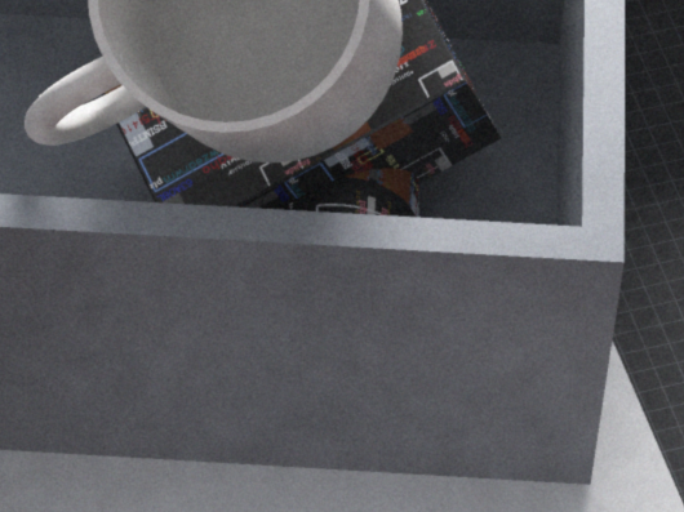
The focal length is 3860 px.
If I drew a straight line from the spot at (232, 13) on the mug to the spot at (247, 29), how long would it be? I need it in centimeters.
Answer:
0.7 cm.
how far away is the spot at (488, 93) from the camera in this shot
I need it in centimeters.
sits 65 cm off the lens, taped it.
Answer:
65 cm.
